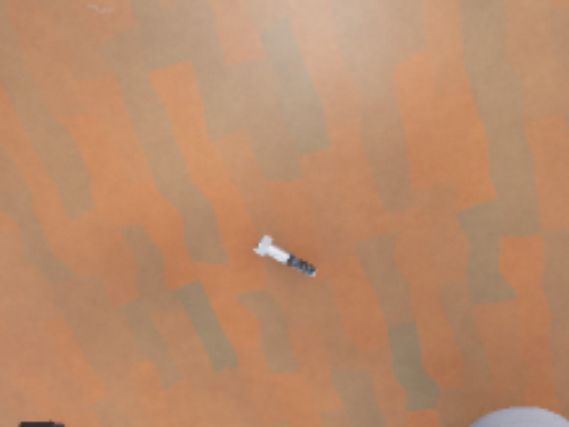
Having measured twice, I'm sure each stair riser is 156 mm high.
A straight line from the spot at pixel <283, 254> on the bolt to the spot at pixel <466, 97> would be 73 mm long.
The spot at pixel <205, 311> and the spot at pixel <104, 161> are 60 mm apart.
